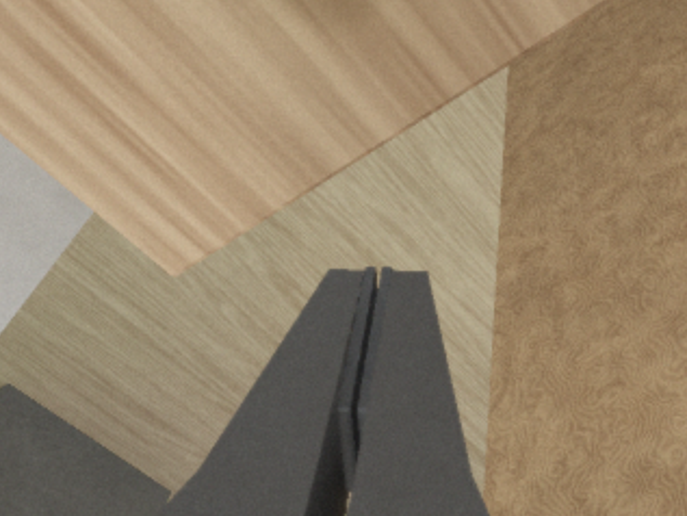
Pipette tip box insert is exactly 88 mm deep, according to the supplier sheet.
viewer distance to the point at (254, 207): 260 mm.
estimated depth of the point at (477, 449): 1707 mm.
